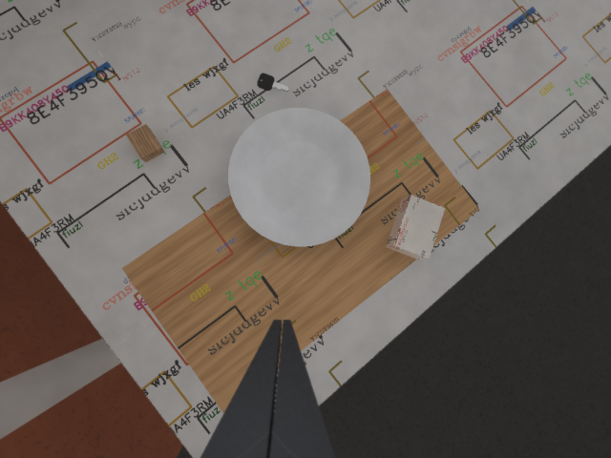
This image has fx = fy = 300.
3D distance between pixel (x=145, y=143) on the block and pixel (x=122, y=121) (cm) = 5.4
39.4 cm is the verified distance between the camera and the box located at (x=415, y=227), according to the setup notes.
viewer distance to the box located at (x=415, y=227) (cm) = 39.4
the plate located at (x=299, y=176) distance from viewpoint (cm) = 41.5
